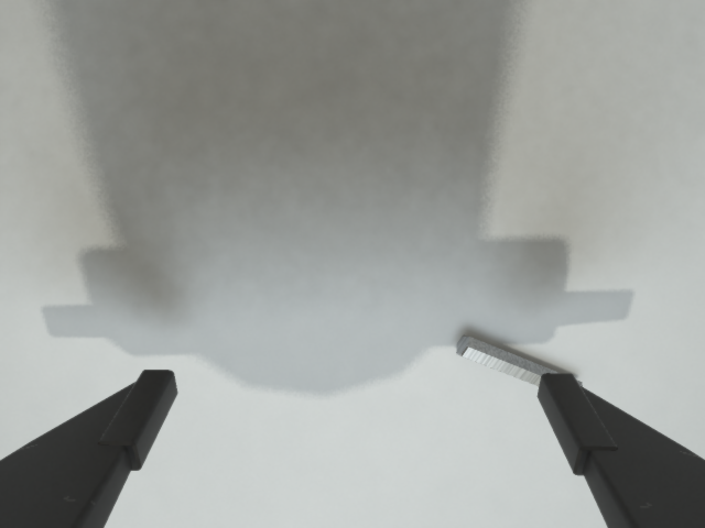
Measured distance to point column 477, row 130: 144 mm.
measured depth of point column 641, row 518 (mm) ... 102
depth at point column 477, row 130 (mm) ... 144
